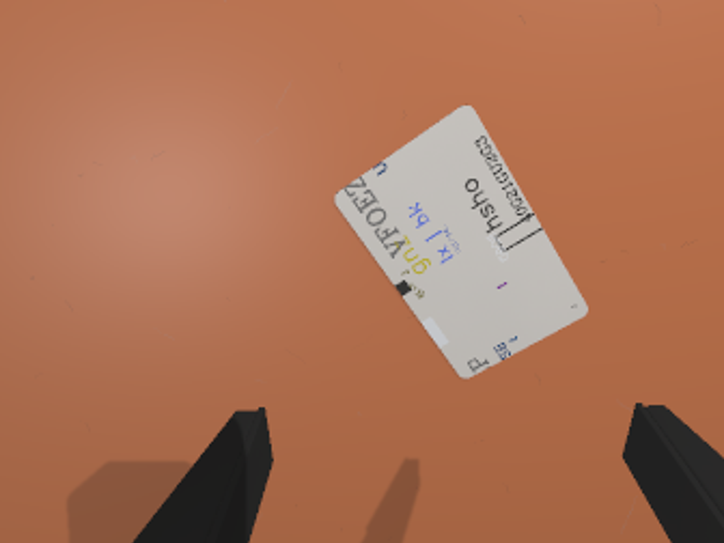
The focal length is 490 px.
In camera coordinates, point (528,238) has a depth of 6.5 in.
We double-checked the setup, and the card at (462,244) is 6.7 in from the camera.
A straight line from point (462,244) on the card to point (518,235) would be 0.8 in long.
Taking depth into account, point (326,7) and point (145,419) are 6.8 in apart.
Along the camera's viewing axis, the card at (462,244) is 6.7 in out.
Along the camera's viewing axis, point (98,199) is 7.1 in out.
